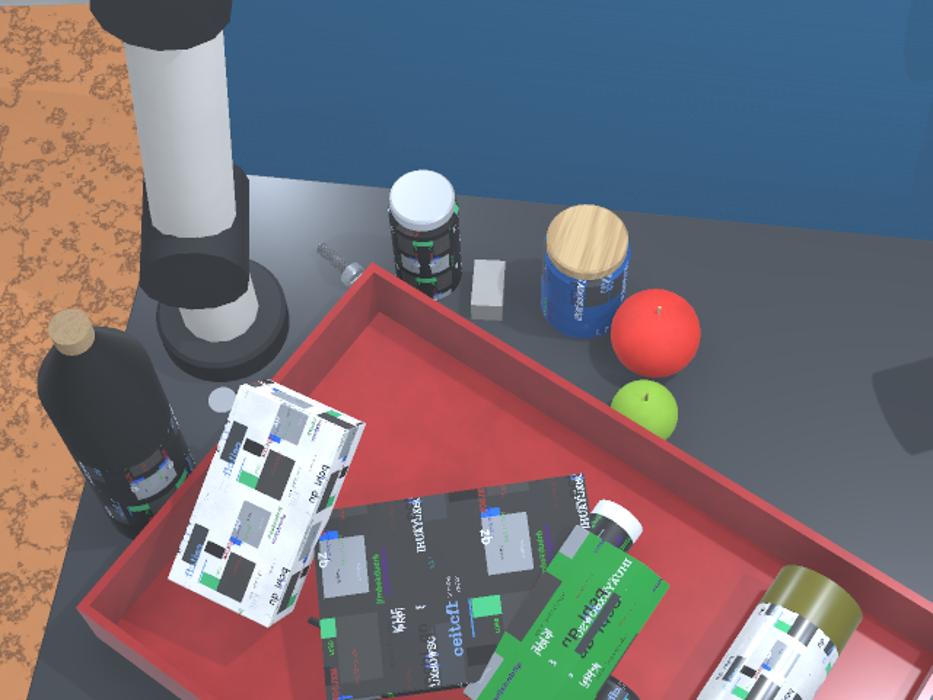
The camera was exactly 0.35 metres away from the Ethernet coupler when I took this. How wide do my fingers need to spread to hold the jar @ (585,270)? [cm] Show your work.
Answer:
Depth ≈ 140.6 cm
Edges: (543, 269), (628, 272)
Apparent size = √((628 - 543)² + (272 - 269)²) = 85 px
Focal length ≈ 1590 px
Actual size = depth · apparent size / focal length = 140.6 · 85 / 1590 = 7.5 cm
